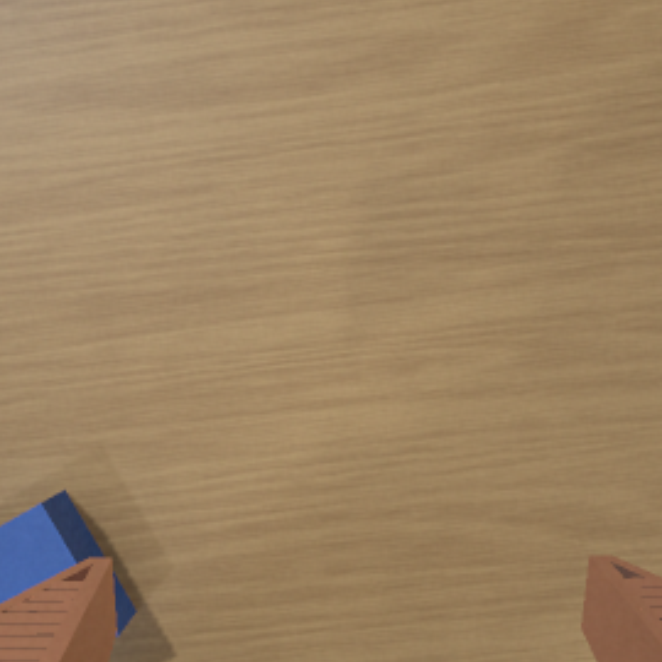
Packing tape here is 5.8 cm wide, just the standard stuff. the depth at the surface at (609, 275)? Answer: About 23.2 cm.
